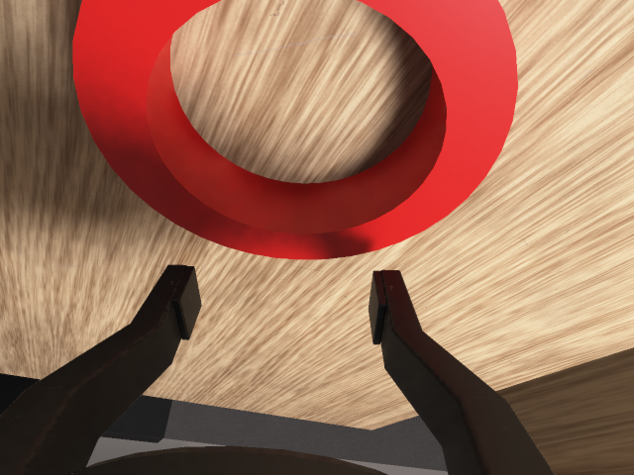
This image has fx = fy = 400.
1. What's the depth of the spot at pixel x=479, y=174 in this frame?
The range from the camera to the spot at pixel x=479, y=174 is 4.4 inches.
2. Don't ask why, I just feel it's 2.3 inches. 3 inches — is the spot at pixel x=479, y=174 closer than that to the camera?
No.
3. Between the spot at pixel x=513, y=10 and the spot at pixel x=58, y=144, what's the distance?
Measured in 3D, the distance from the spot at pixel x=513, y=10 to the spot at pixel x=58, y=144 is 5.7 inches.
